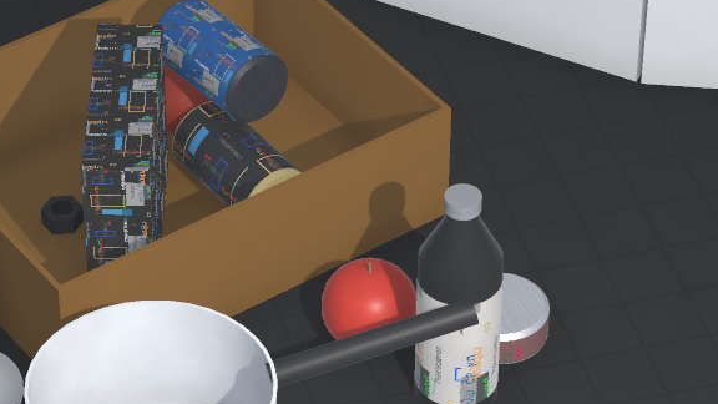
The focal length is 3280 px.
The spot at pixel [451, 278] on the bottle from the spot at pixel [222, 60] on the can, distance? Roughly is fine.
The segment joining the spot at pixel [451, 278] on the bottle and the spot at pixel [222, 60] on the can has a length of 0.3 meters.
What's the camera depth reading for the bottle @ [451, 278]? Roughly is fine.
The z-distance from the camera to the bottle @ [451, 278] is 2.6 meters.
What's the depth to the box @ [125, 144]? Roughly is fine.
The distance from the camera to the box @ [125, 144] is 2.7 meters.
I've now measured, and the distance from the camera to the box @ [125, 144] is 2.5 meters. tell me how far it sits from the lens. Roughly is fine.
The scene depth at the box @ [125, 144] is 2.5 meters.
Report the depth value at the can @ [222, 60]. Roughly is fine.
Seen from the camera, the can @ [222, 60] lies at a depth of 2.6 meters.
